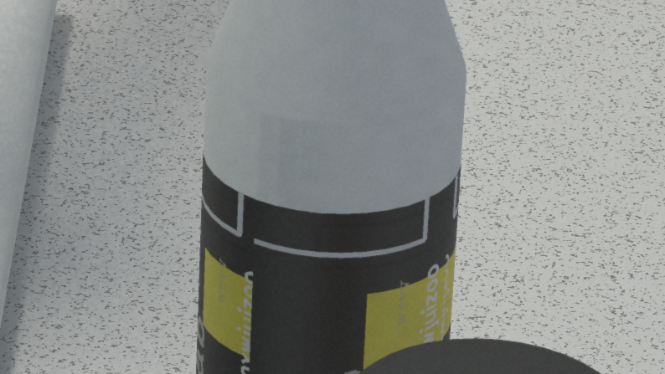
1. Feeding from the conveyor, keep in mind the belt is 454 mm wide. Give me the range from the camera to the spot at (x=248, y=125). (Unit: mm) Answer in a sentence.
The camera depth at the spot at (x=248, y=125) is 906 mm.
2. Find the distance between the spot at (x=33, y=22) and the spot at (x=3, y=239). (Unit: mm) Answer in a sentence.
A string stretched from the spot at (x=33, y=22) to the spot at (x=3, y=239) would measure 135 mm.
